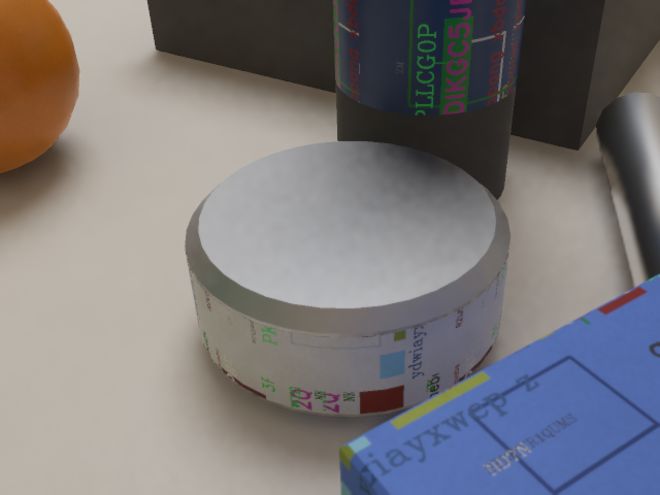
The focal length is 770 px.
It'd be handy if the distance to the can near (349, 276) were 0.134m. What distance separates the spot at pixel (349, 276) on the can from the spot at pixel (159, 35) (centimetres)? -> Around 24.7 centimetres, point to point.
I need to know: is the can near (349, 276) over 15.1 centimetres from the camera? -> yes
